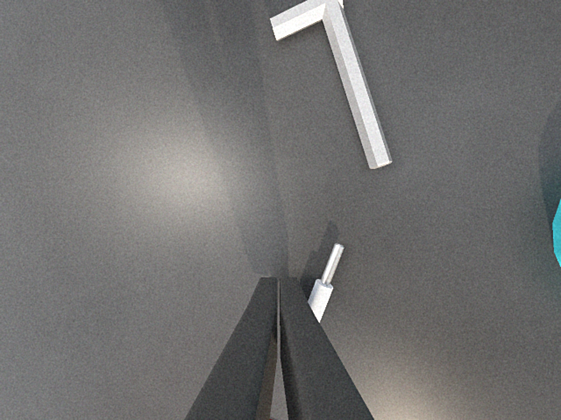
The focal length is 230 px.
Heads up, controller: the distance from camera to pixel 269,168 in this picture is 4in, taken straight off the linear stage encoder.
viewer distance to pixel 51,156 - 5in
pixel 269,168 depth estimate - 4in
